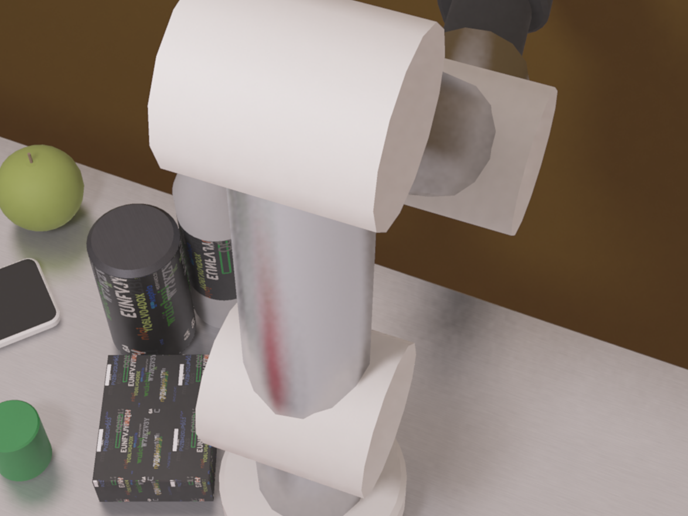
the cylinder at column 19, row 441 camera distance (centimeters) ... 88
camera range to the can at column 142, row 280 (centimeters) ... 88
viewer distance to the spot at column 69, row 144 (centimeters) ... 169
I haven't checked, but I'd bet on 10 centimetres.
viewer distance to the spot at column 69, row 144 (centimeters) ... 169
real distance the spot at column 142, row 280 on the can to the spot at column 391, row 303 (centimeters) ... 22
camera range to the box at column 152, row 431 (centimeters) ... 90
